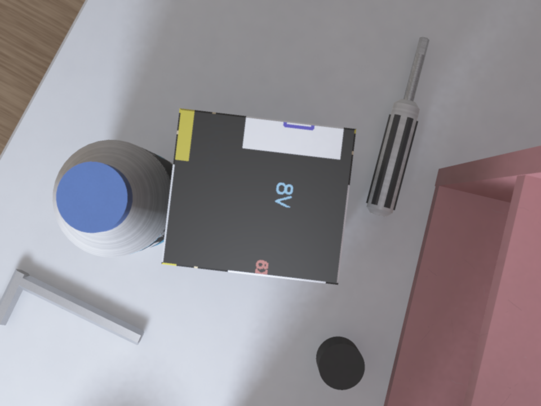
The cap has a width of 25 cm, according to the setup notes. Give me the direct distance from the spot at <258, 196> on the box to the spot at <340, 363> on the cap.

139mm

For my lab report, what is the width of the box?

78mm

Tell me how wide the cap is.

That 25 cm doesn't fit this picture. I'd estimate 25mm.

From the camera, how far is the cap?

445mm

